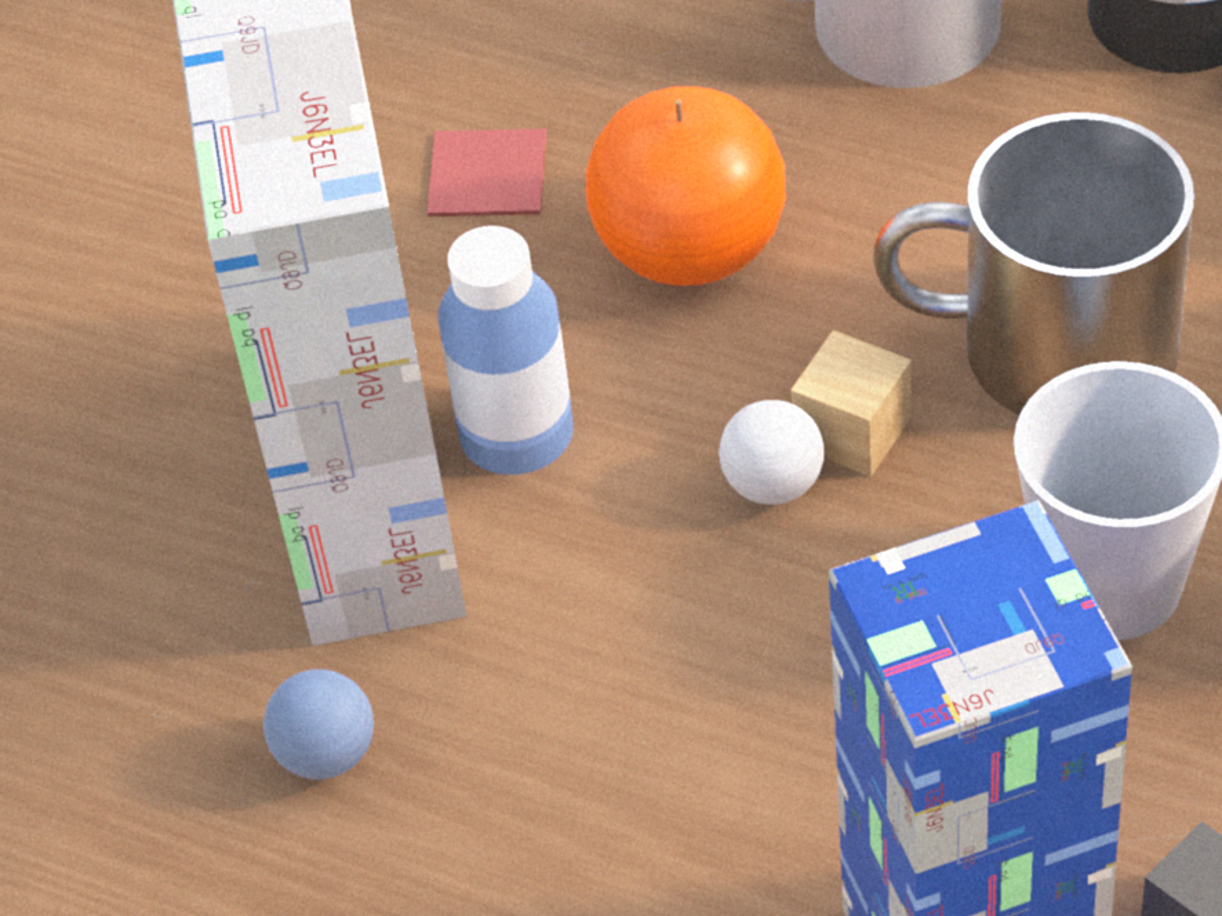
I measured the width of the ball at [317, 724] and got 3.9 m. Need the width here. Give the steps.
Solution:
3.9 m can't be right, so I'll go by the picture.
Depth ≈ 118.4 cm
Edges: (264, 724), (373, 724)
Apparent size = 373 - 264 = 109 px
Focal length ≈ 3290 px
Real size = depth × apparent size / focal length = 118.4 × 109 / 3290 = 3.9 cm
